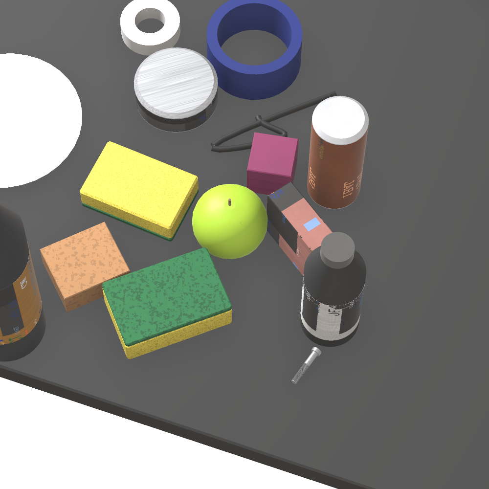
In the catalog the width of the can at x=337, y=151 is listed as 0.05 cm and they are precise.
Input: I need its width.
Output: That 0.05 cm doesn't fit this picture. I'd estimate 0.05 m.
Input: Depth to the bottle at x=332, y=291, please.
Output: 1.54 m
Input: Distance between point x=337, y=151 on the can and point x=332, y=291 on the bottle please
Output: 0.14 m
